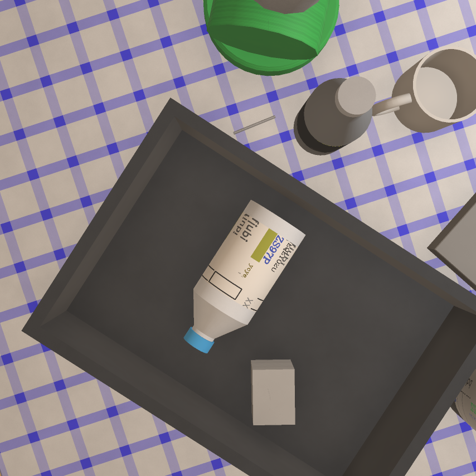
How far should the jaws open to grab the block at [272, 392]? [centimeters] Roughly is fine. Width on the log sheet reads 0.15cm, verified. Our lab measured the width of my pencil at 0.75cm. I think there's been a mix-up: it looks like 4cm, not 0.15cm.
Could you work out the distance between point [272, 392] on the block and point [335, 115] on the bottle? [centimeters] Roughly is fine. ~30cm.
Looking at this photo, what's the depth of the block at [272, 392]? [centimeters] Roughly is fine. ~78cm.
